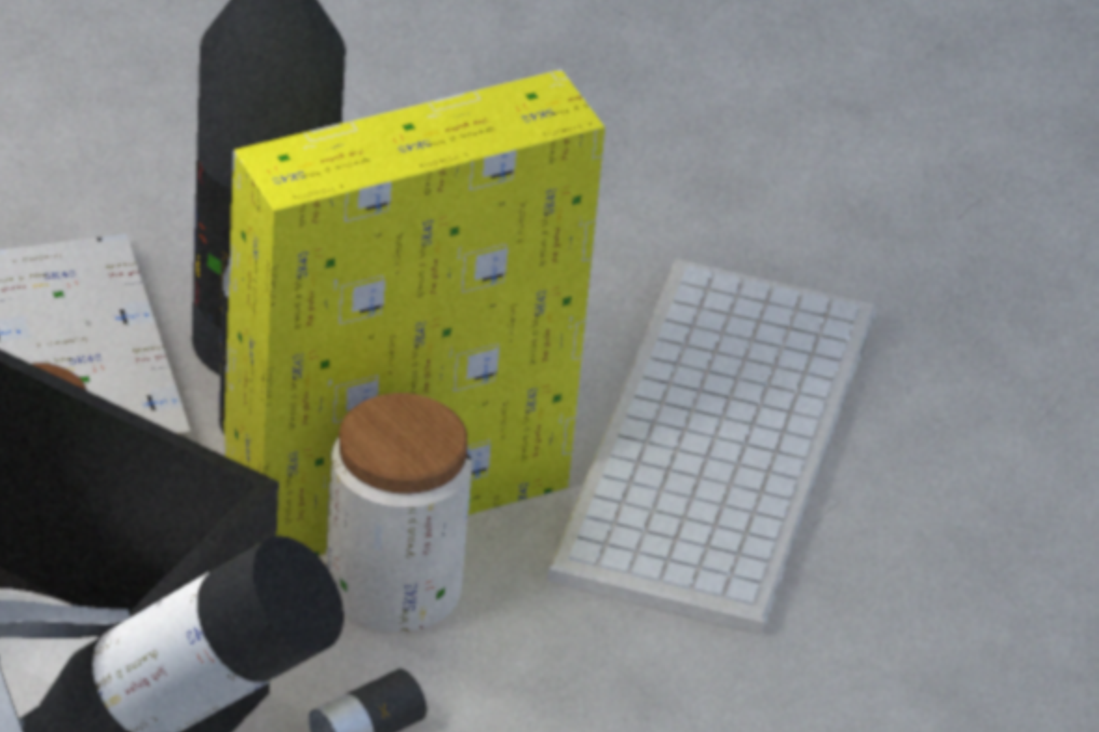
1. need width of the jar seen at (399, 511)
0.08 m
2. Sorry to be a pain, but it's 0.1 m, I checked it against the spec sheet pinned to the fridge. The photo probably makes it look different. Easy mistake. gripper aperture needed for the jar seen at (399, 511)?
0.1 m
